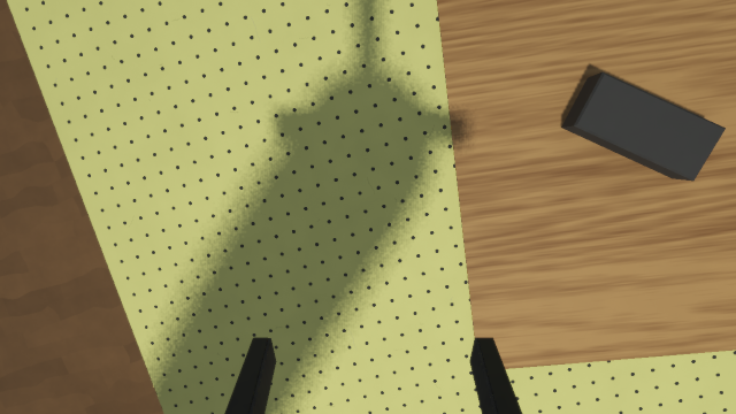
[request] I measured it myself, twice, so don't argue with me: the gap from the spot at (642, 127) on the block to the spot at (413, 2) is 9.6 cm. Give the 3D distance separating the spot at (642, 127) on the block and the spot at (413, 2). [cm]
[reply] 9.6 cm
